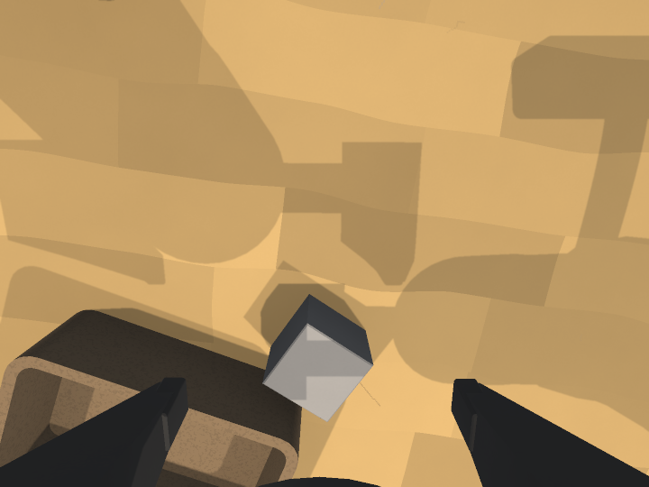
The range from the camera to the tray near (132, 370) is 17 centimetres.
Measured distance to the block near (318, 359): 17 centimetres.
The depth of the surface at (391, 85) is 17 centimetres.
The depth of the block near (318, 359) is 17 centimetres.
